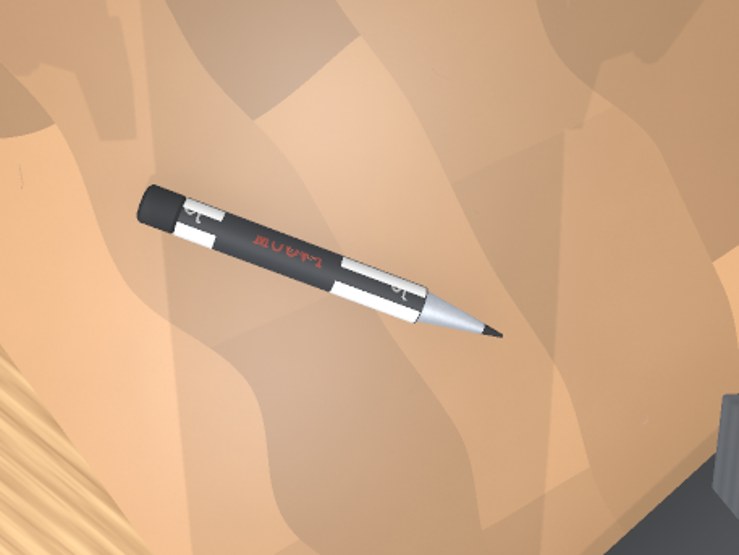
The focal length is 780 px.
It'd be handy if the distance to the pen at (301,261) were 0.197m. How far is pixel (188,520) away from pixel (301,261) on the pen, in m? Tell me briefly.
0.091m
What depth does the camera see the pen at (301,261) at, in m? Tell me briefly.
I'd say 0.209m.
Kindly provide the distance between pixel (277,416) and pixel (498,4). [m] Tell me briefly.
Just about 0.132m.
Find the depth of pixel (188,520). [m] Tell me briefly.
The depth is 0.239m.
